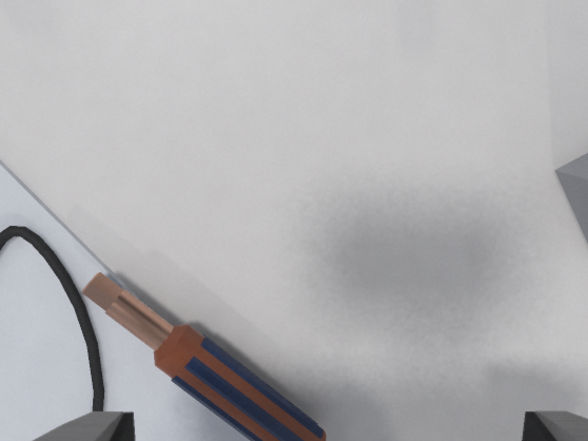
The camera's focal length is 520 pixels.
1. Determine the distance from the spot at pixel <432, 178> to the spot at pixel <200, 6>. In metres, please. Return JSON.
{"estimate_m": 0.092}
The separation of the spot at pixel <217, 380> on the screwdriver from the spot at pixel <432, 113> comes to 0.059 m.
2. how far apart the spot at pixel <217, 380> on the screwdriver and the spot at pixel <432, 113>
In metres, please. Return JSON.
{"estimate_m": 0.059}
